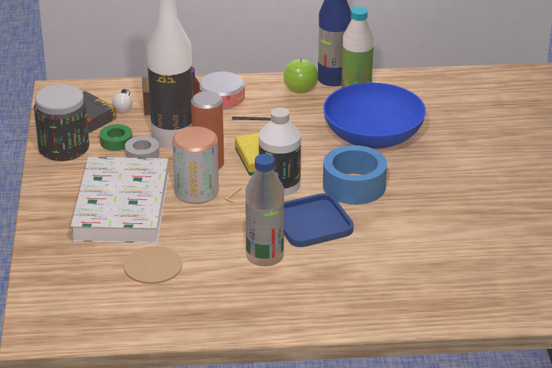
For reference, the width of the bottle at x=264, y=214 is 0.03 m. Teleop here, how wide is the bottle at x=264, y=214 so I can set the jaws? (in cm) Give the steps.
Real size = 3.0 cm (from the question)
There's nothing to calculate: the width is 3.0 cm.
